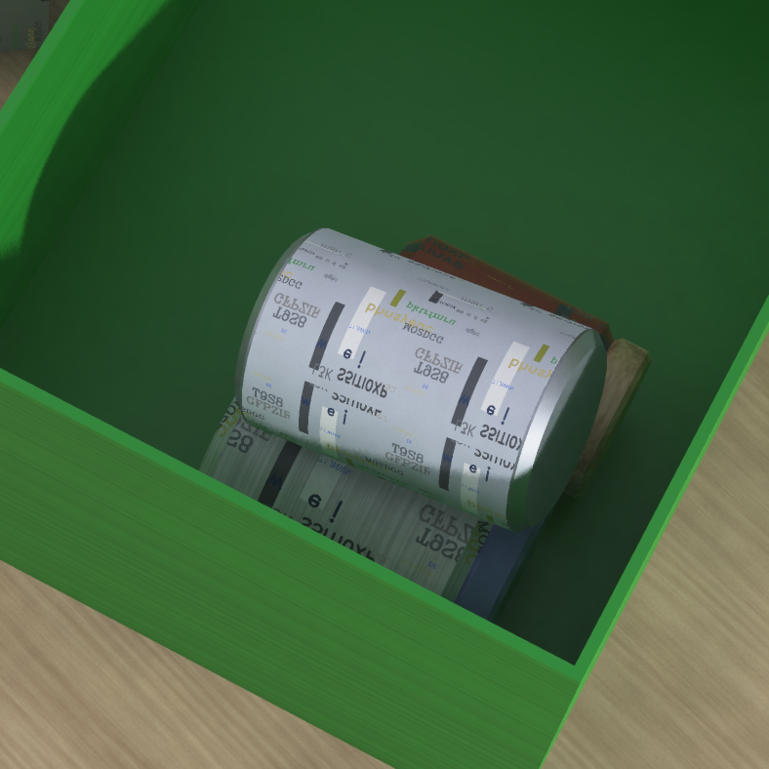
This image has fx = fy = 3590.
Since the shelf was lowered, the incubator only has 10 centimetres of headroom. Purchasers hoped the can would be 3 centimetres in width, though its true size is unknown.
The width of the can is 7 centimetres.
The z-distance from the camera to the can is 120 centimetres.
